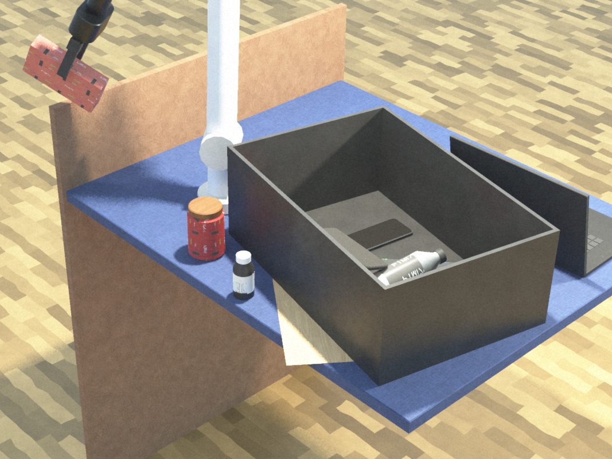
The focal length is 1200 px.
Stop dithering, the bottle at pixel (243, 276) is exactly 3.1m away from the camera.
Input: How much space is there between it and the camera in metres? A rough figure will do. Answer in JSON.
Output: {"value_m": 3.1}
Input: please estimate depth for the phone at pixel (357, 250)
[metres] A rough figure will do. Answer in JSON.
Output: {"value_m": 3.1}
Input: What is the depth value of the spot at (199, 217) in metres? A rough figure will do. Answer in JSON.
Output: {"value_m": 3.2}
